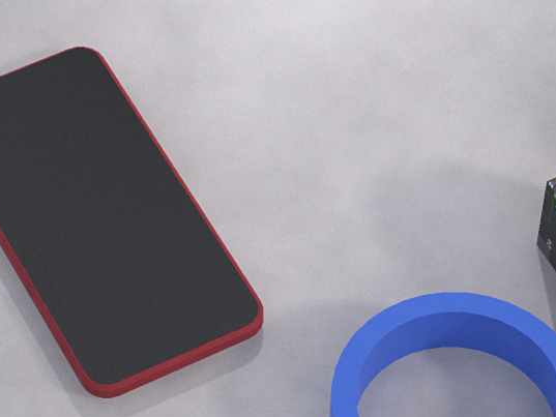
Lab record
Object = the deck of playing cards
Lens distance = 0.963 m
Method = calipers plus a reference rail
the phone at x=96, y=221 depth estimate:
1.034 m.
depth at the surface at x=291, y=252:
1.037 m.
